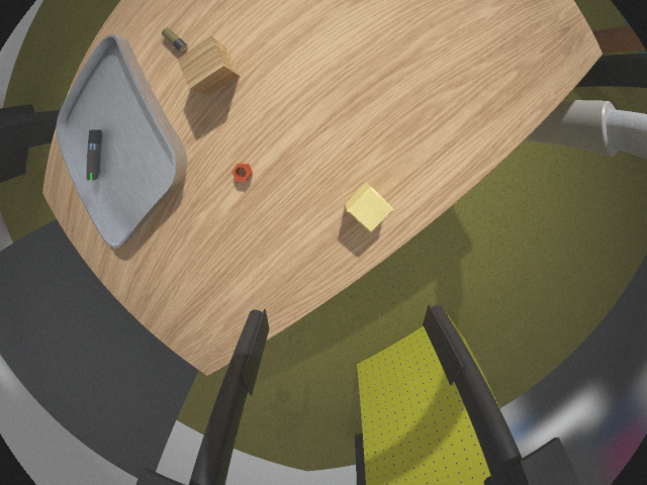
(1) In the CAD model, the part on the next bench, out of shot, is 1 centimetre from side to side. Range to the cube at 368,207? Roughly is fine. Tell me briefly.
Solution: 19 centimetres.
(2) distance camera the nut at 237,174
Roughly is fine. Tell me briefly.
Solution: The depth is 20 centimetres.
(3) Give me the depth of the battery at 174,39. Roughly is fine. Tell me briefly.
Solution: I'd say 14 centimetres.
